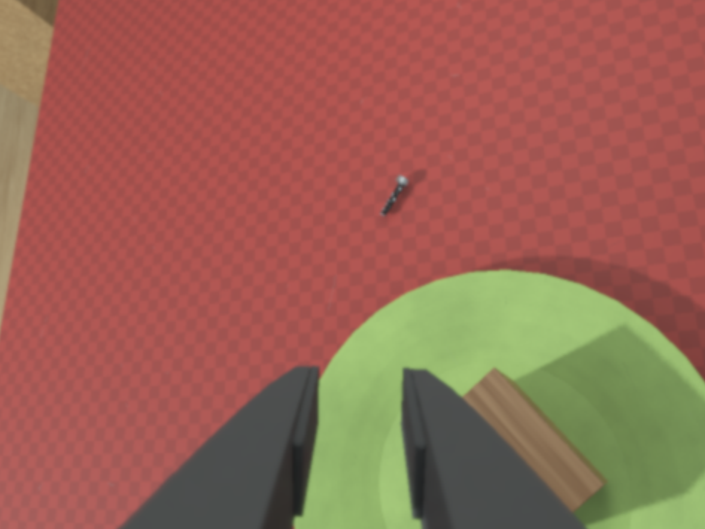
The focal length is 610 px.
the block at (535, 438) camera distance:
31.4 centimeters
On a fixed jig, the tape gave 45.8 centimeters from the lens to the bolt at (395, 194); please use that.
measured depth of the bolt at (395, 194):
45.8 centimeters
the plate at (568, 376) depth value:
37.3 centimeters
